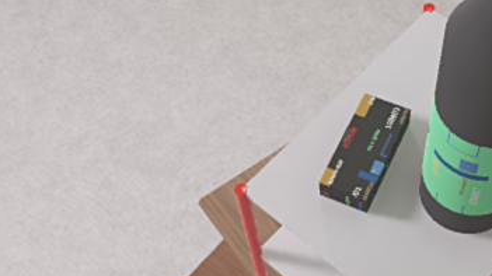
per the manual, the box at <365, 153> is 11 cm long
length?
11 cm.

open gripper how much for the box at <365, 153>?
5.1 cm.

